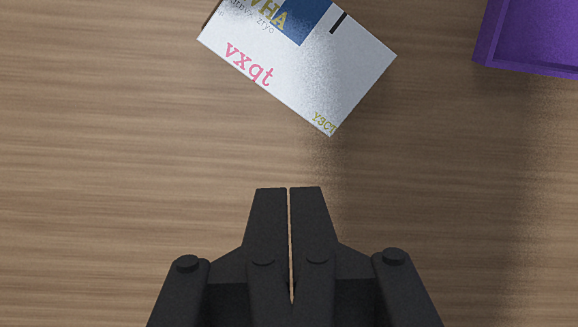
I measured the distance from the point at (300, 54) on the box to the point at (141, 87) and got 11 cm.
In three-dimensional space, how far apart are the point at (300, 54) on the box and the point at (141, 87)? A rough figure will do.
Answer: 11 cm
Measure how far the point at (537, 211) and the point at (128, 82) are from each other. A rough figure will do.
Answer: ~31 cm
